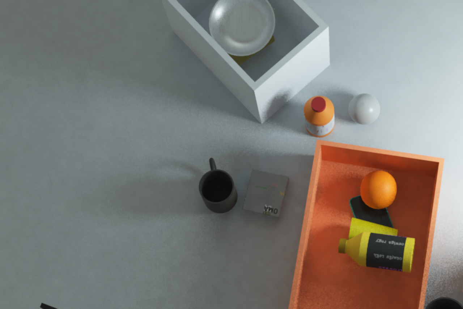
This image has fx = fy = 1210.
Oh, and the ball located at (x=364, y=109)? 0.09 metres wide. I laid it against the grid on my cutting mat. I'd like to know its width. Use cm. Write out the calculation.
True span = 9.0 cm (given)
There's nothing to calculate: the width is 9.0 cm.
